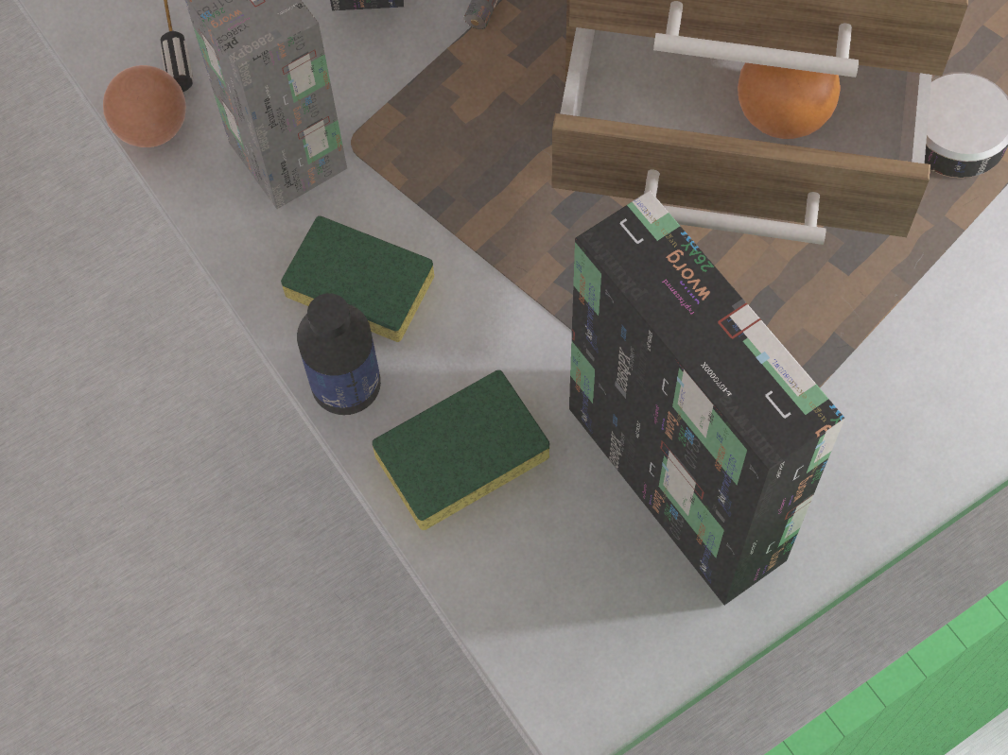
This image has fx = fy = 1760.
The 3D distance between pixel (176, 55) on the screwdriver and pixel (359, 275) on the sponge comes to 0.27 m.
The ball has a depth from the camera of 1.41 m.
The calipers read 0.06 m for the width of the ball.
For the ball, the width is 0.06 m.
